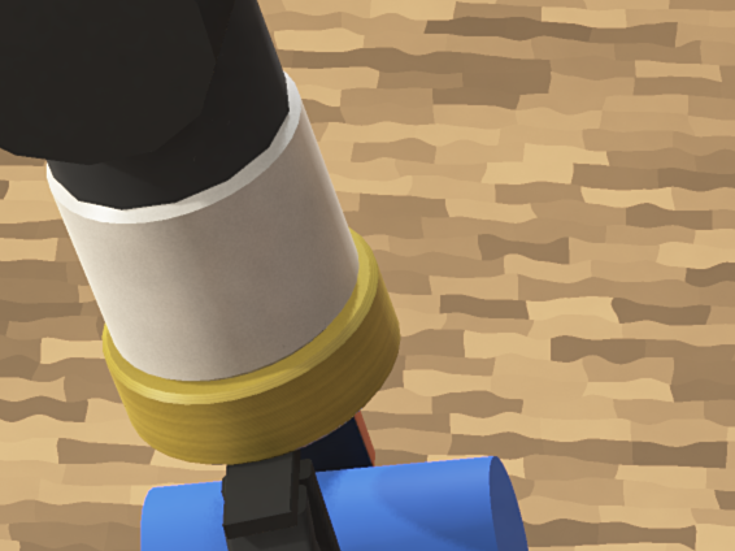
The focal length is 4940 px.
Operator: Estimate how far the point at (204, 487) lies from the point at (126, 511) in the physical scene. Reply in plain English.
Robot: Roughly 1.08 meters in a straight line.
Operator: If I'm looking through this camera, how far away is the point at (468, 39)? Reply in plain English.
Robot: Estimated at 2.72 meters.
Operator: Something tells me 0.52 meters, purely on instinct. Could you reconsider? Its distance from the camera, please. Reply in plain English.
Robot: I'd estimate 2.72 meters.
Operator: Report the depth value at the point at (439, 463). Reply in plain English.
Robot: It's 1.38 meters away.
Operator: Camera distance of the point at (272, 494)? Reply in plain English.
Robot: The camera is 1.31 meters from the point at (272, 494).
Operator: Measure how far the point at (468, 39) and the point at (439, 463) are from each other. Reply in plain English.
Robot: 1.34 meters or so.
